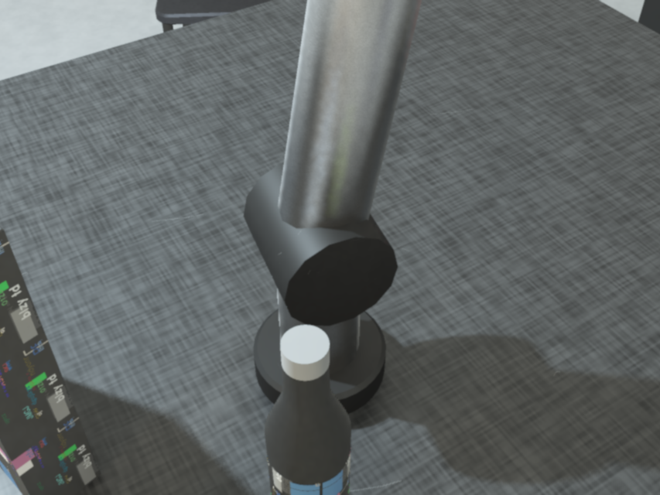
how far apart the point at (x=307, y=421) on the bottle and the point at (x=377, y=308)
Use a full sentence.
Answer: Taking depth into account, the point at (x=307, y=421) on the bottle and the point at (x=377, y=308) are 306 mm apart.
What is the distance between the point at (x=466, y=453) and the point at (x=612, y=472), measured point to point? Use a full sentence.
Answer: A straight line from the point at (x=466, y=453) to the point at (x=612, y=472) would be 123 mm long.
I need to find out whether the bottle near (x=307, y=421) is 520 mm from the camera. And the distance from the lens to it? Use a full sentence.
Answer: The camera sees the bottle near (x=307, y=421) at a depth of 514 mm.
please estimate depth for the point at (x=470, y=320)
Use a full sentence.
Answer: In camera coordinates, the point at (x=470, y=320) has a depth of 798 mm.
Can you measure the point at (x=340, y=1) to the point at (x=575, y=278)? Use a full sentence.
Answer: The Euclidean distance from the point at (x=340, y=1) to the point at (x=575, y=278) measures 477 mm.
